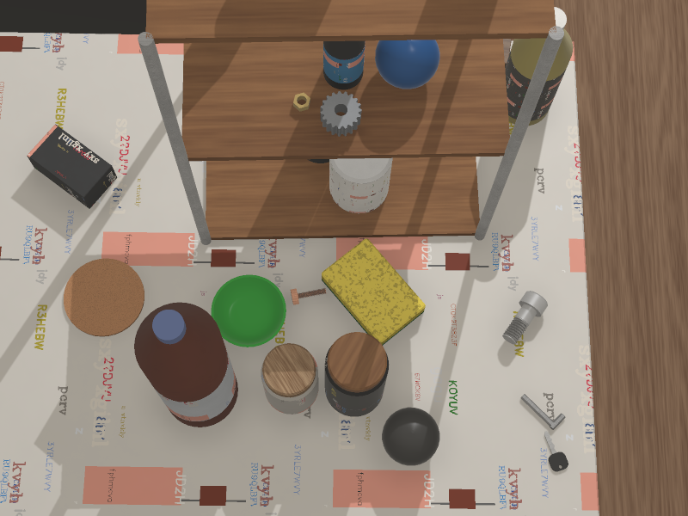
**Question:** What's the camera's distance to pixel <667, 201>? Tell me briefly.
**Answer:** Around 2.339 m.

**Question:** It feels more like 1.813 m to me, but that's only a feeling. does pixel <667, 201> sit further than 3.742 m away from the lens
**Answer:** No.

